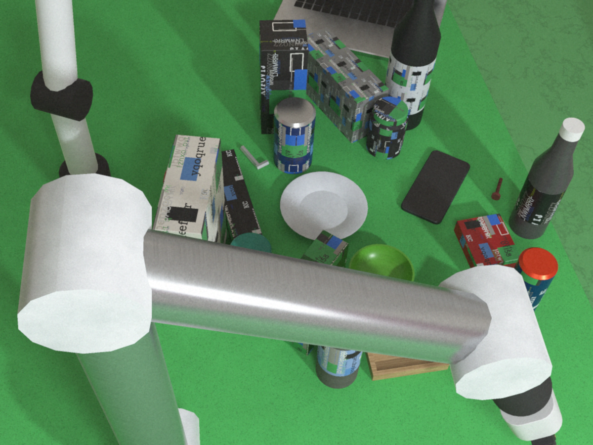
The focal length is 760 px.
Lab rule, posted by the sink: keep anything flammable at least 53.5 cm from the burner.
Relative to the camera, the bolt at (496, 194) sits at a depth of 125.4 cm.
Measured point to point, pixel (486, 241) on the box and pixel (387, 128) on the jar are 24.3 cm apart.
